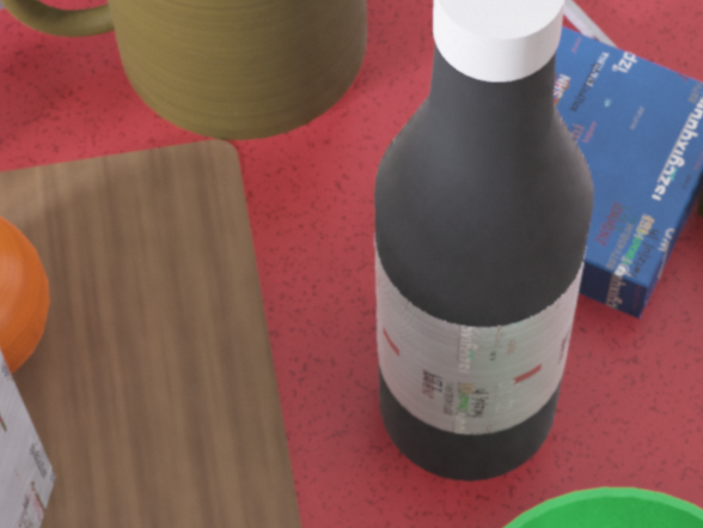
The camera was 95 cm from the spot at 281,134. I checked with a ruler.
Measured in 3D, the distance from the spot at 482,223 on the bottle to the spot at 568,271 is 5.6 cm.
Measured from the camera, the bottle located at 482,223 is 67 cm away.
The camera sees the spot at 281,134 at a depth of 95 cm.
